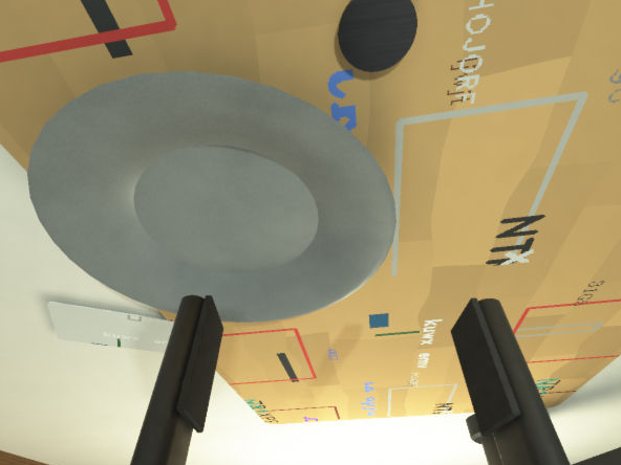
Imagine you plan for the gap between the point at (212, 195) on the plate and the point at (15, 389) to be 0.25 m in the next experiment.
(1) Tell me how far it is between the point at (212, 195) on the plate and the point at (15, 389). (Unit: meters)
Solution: 0.34
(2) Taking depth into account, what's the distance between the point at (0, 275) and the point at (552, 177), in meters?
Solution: 0.29
